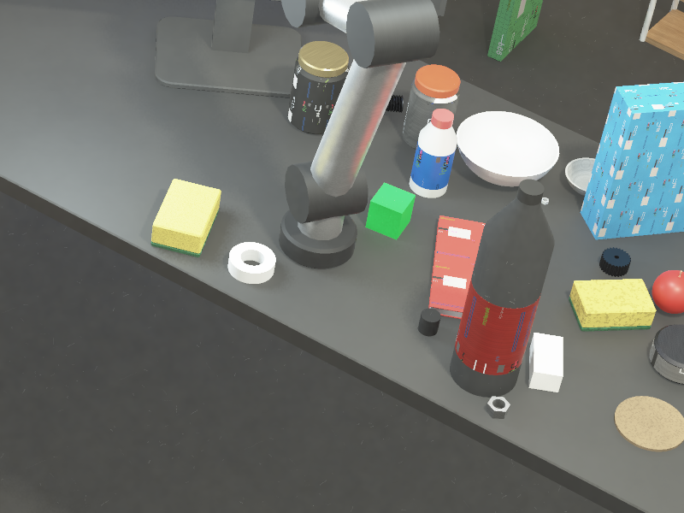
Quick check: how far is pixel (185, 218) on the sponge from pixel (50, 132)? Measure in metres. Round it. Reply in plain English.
Straight-line distance, pixel (185, 218) on the sponge to pixel (50, 132): 0.3 metres.

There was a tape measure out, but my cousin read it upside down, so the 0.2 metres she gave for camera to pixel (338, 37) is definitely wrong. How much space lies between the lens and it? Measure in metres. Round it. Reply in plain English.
The distance from the camera to pixel (338, 37) is 3.1 metres.

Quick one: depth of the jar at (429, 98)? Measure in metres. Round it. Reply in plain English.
Along the camera's viewing axis, the jar at (429, 98) is 2.9 metres out.

